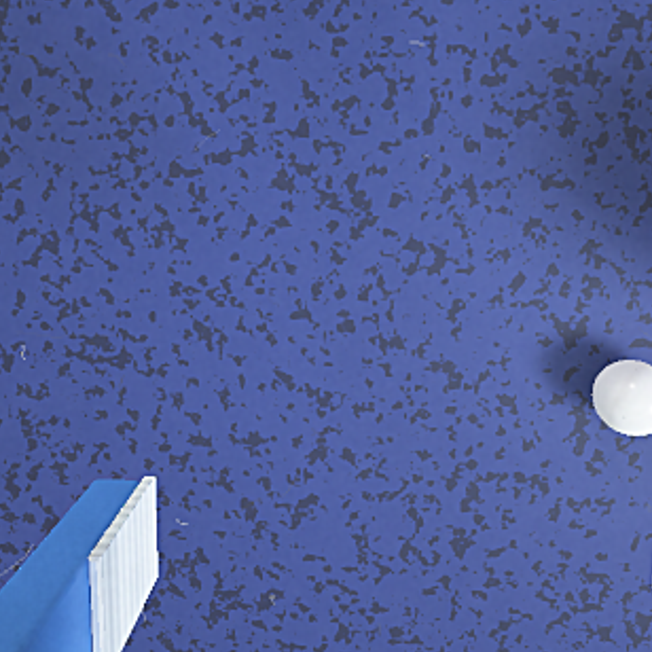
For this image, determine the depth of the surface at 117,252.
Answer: 24.3 centimeters
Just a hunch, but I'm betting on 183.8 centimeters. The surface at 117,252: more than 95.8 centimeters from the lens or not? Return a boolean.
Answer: False
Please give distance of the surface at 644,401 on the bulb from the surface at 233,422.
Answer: 15.6 centimeters
